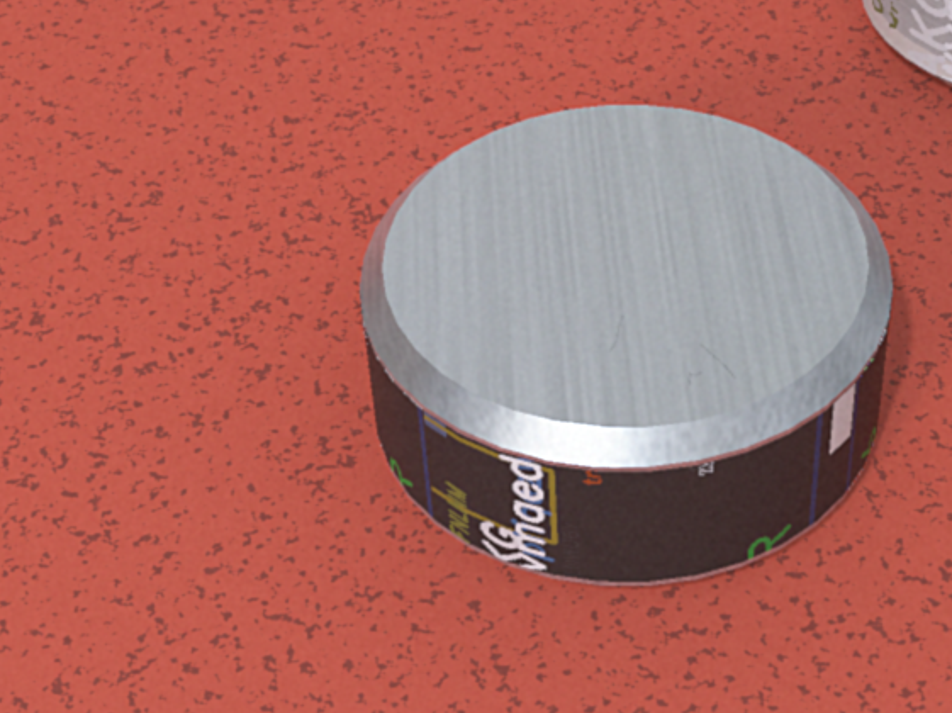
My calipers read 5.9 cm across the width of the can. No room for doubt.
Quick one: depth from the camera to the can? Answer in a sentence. Seen from the camera, the can lies at a depth of 23.4 cm.
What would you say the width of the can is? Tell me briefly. The can has a width of 5.9 cm.
